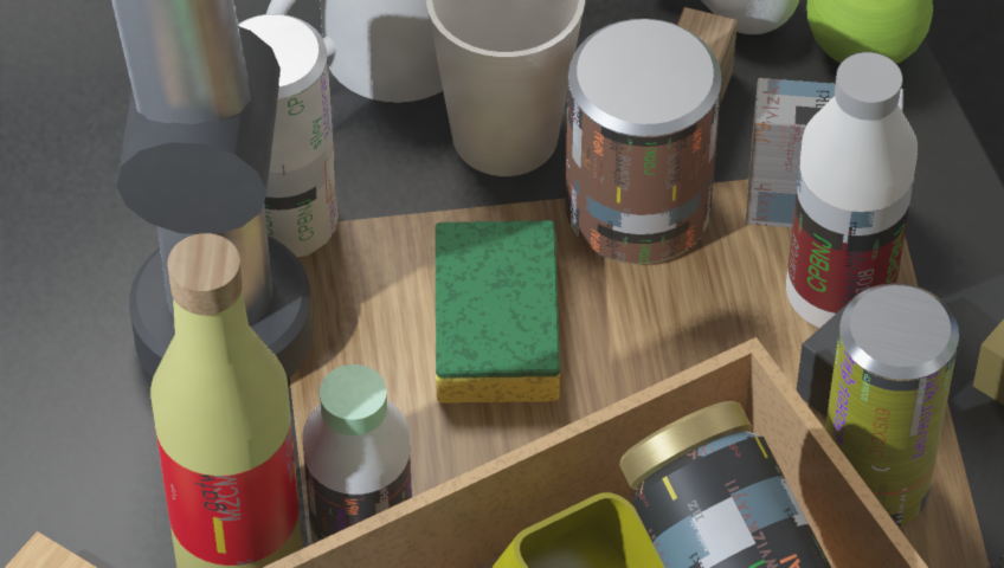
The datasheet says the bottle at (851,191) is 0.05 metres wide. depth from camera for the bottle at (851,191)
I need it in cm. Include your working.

Real size ≈ 5.0 cm (from the question)
Endpoints: (797, 184), (909, 198)
Size in the image = √((909 - 797)² + (198 - 184)²) = 113 px
Focal length ≈ 3290 px
Distance = focal length · real size / size in the image = 3290 · 5.0 / 113 = 145.6 cm
